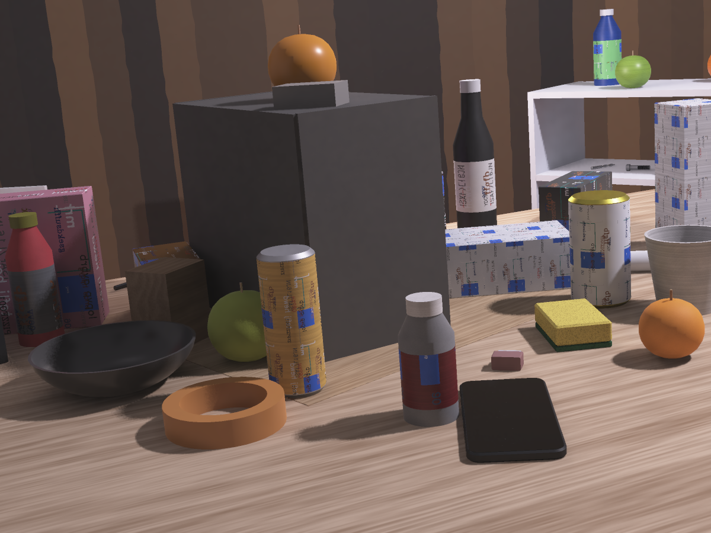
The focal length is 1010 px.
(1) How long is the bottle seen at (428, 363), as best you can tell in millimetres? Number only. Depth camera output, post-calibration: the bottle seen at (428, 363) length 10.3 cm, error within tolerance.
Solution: 103
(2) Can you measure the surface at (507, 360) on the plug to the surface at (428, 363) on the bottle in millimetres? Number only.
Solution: 139
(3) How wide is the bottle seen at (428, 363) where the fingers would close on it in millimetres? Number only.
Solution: 43
